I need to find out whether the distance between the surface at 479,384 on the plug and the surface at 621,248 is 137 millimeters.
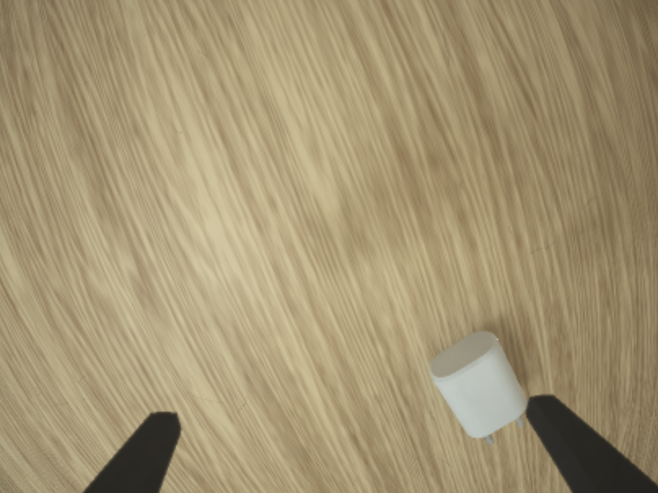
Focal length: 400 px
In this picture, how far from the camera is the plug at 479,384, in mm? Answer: 160 millimeters
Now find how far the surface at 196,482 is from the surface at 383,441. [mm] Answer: 120 millimeters
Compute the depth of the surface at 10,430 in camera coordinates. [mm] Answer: 207 millimeters
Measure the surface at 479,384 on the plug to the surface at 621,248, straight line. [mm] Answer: 105 millimeters
